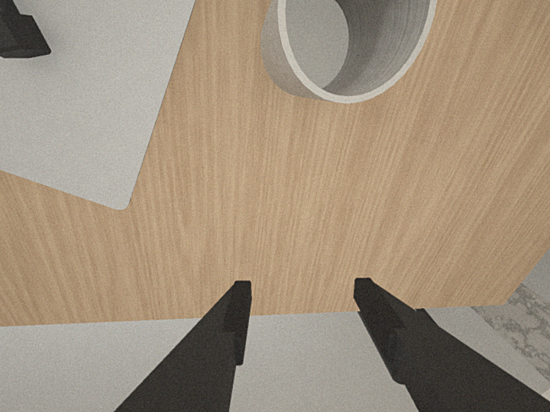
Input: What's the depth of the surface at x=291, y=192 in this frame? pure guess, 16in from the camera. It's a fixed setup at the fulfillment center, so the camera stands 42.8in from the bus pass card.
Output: 8.5in
